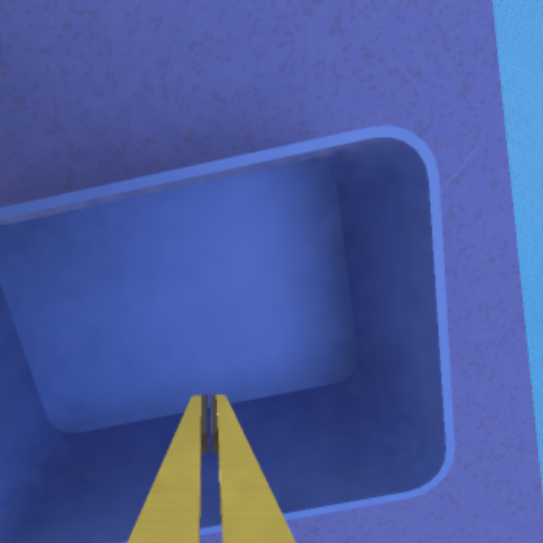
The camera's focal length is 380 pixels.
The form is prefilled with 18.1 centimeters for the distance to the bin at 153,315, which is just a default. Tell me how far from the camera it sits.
16.7 centimeters

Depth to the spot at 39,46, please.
14.1 centimeters

